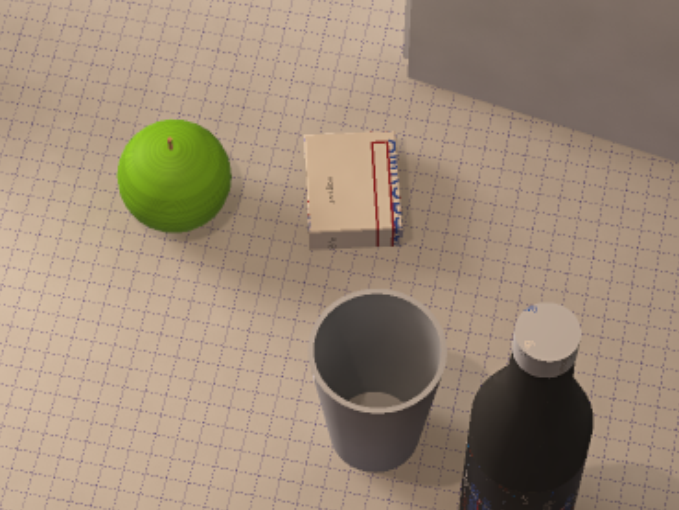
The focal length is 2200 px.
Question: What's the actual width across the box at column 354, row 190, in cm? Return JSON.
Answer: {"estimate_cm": 5.2}

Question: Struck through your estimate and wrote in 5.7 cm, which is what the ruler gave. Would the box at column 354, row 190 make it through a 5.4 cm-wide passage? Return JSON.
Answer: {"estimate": false}

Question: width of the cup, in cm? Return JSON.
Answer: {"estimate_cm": 7.7}

